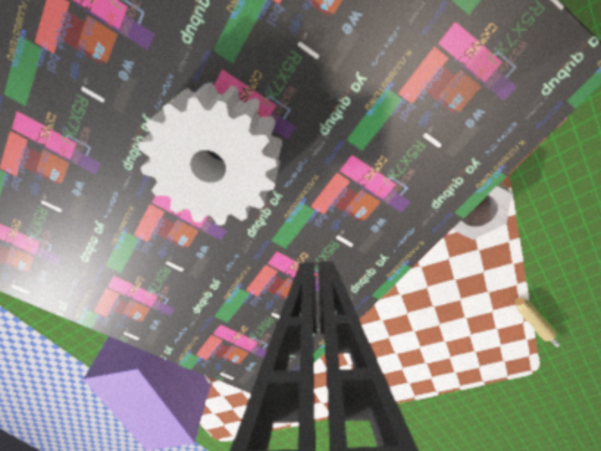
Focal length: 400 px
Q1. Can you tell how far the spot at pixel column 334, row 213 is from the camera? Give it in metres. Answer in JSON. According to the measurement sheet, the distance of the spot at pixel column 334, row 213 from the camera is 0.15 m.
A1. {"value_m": 0.15}

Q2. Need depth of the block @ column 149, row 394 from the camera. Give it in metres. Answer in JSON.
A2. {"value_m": 0.258}

